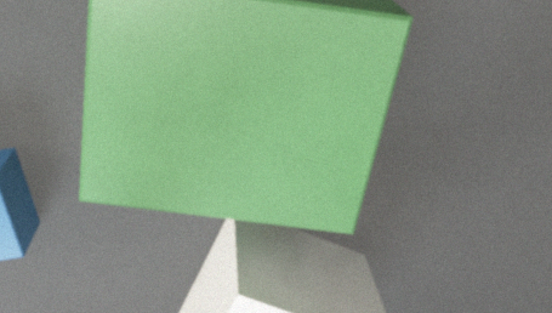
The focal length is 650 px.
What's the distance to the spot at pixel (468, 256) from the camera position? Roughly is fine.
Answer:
0.21 m
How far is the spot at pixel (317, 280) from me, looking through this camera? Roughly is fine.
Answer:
0.18 m
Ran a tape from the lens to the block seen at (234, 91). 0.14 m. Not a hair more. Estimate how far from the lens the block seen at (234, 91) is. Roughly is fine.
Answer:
0.14 m
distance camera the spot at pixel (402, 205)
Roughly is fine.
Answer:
0.19 m
